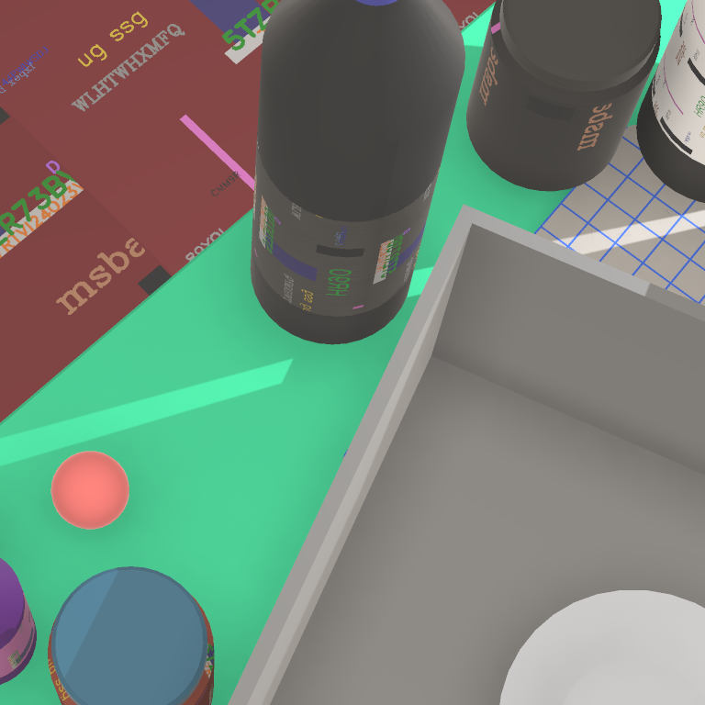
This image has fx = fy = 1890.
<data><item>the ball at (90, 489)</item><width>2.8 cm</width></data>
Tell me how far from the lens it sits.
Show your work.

Real size = 2.8 cm (as stated)
Opposite edges: (51, 489), (128, 489)
Size in pixels = 128 - 51 = 77 px
Depth = focal length * real size / size in pixels = 1890 * 2.8 / 77 = 68.7 cm
